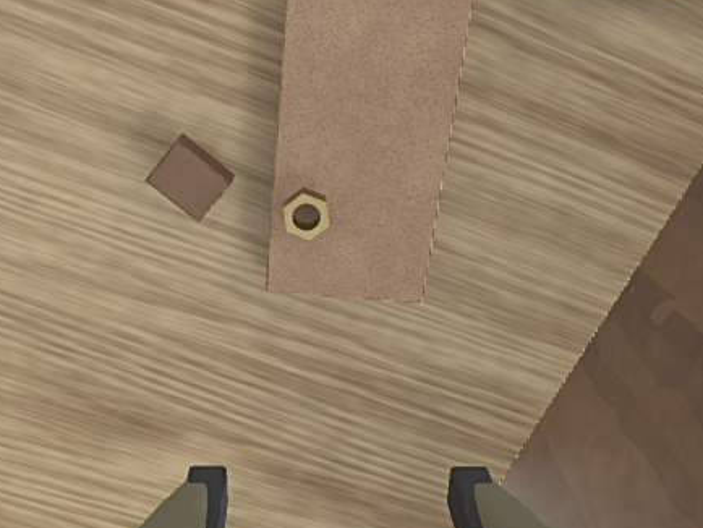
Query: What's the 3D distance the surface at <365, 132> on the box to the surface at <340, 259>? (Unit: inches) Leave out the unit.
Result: 2.4
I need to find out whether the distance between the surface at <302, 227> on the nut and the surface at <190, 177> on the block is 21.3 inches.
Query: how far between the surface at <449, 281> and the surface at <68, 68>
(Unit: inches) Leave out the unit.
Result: 8.3
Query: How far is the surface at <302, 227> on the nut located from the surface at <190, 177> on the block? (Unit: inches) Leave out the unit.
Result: 2.2
